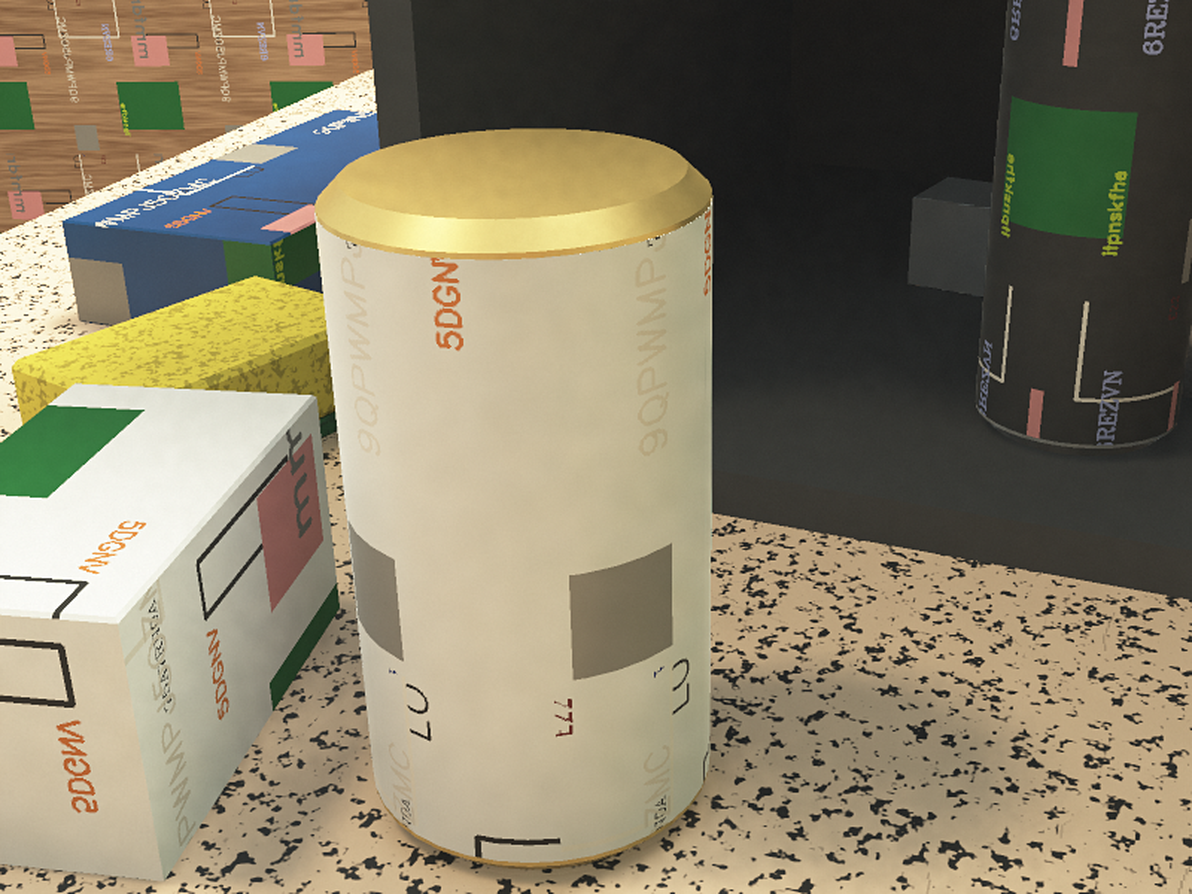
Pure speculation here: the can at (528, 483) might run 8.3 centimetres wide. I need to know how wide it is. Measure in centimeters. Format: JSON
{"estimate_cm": 6.3}
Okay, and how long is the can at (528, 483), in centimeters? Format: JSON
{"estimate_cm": 13.2}
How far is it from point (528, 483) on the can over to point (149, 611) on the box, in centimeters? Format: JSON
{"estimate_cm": 7.5}
